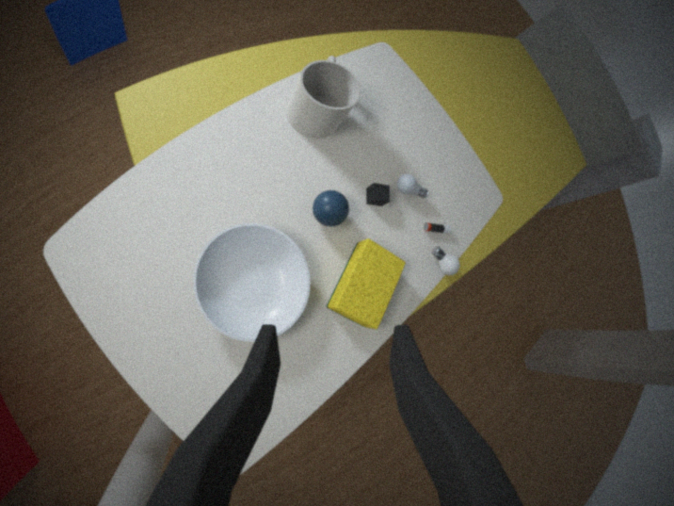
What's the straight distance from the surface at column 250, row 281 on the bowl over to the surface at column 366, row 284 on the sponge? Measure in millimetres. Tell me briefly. Roughly 146 millimetres in a straight line.
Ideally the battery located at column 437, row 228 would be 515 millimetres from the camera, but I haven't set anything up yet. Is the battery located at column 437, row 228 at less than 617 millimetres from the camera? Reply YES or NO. YES
